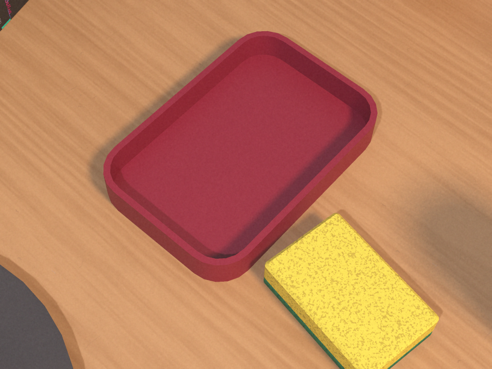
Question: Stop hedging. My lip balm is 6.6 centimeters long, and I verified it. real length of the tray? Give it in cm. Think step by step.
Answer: Distance ≈ 56.6 cm
Opposite edges: (152, 238), (323, 62)
Size in pixels = √((323 - 152)² + (238 - 62)²) = 245 px
Focal length ≈ 870 px
Actual size = distance × size in pixels / focal length = 56.6 × 245 / 870 = 15.9 cm
